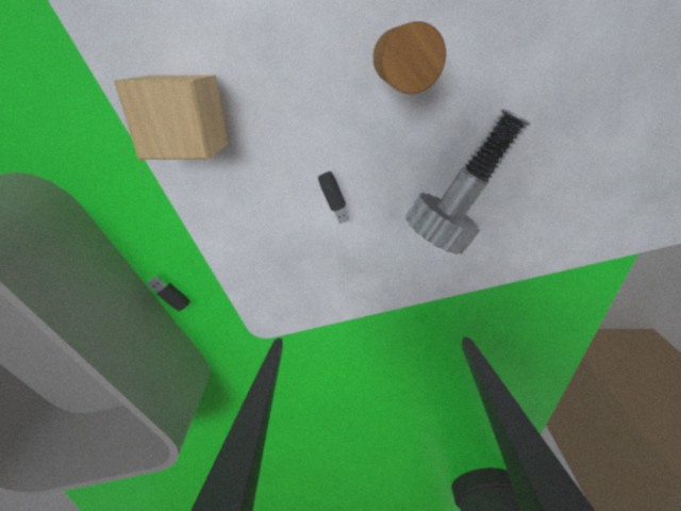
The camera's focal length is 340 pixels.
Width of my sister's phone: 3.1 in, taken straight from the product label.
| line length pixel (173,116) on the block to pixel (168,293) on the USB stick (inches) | 6.2 |
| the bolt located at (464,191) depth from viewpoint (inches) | 8.5 |
